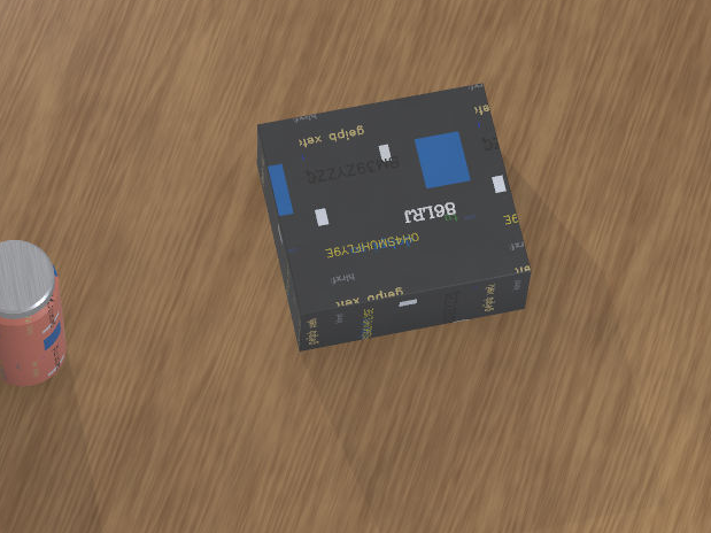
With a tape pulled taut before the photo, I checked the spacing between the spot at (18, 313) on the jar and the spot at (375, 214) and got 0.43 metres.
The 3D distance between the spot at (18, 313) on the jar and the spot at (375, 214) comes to 0.43 metres.
